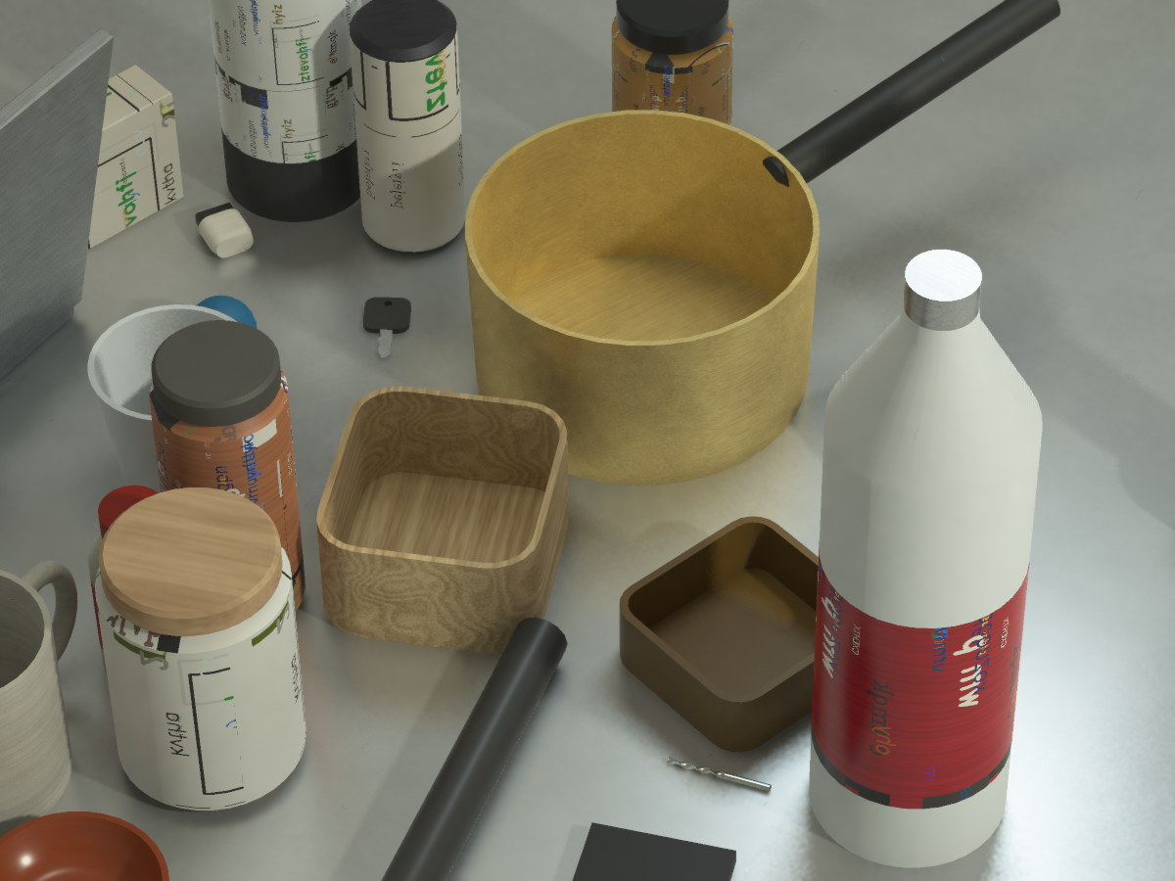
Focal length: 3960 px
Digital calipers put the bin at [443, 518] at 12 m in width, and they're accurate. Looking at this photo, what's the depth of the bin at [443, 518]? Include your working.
12 m can't be right, so I'll go by the picture.
Real size: about 11.9 cm
Edge pixels: (320, 503), (565, 535)
Apparent size = sqrt((565 - 320)^2 + (535 - 503)^2) = 247 px
Depth = focal length * real size / apparent size = 3960 * 11.9 / 247 = 190.8 cm
